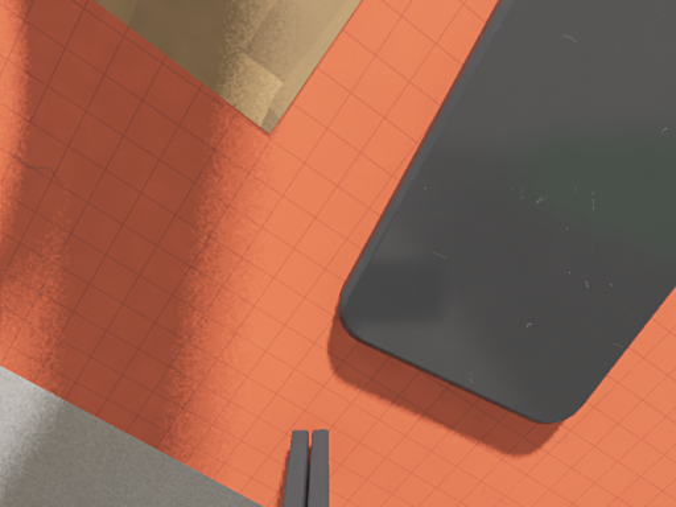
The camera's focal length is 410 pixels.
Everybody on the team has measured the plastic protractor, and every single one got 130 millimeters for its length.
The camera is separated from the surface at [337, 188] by 105 millimeters.
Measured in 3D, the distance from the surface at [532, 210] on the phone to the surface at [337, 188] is 47 millimeters.
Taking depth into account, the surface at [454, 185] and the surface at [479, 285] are 26 millimeters apart.
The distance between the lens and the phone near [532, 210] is 98 millimeters.
